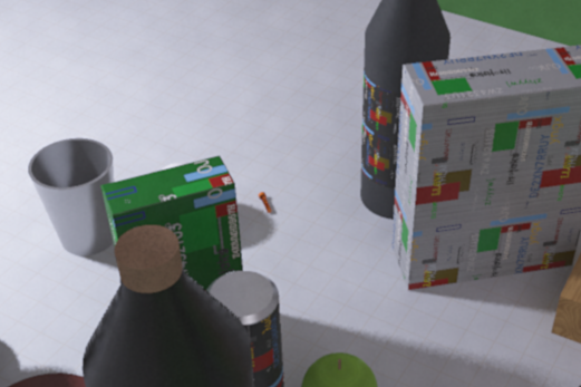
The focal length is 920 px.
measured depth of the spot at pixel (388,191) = 88.8 cm
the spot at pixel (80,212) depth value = 84 cm
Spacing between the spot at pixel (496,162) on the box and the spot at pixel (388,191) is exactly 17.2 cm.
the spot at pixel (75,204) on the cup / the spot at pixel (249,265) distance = 18.3 cm
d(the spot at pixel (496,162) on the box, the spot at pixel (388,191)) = 17.2 cm
